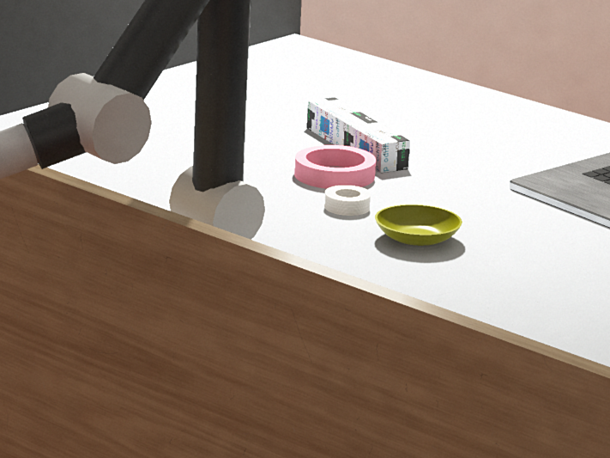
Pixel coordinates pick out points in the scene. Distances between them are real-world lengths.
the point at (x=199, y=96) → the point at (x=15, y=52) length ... 0.76 meters
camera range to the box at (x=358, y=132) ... 3.19 meters
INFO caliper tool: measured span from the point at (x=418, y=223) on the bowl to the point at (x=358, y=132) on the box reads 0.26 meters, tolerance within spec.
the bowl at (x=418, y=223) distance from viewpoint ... 2.95 meters
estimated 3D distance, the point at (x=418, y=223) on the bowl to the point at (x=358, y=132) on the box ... 0.26 meters
